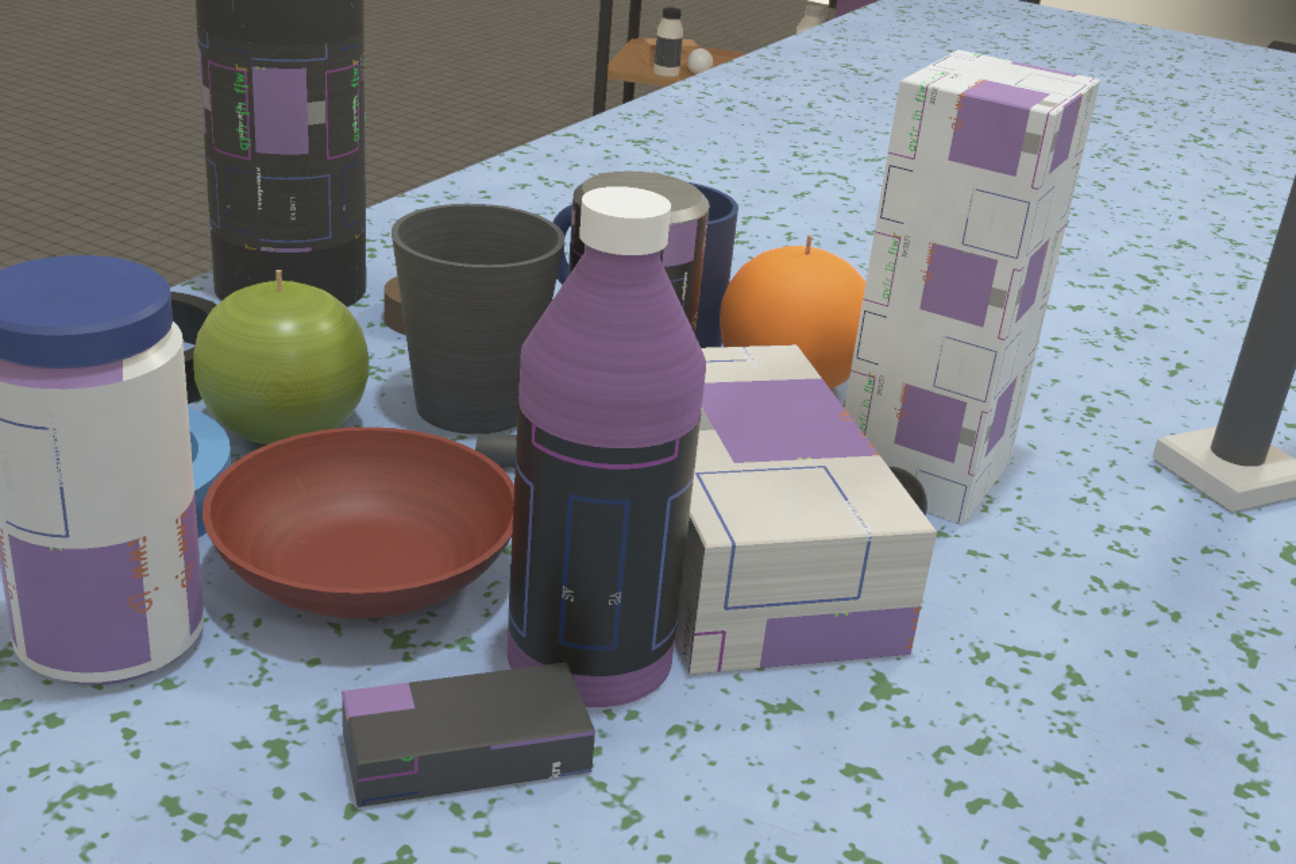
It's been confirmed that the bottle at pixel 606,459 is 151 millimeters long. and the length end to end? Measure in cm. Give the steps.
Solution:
Real size ≈ 15.1 cm, as given
So the length is 15.1 cm.
